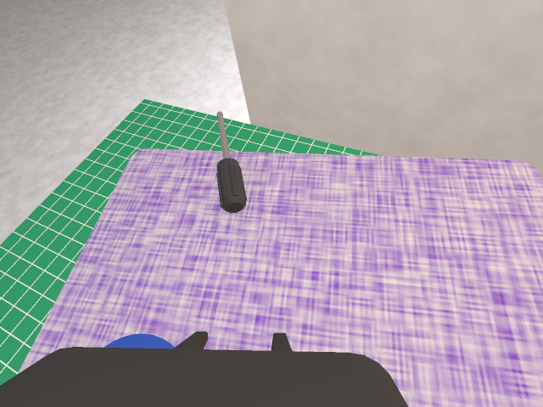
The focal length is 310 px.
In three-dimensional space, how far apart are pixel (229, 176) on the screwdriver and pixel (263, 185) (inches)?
1.4 in

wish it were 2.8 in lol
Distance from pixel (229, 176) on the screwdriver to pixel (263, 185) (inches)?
1.4 in

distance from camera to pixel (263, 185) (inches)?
12 in

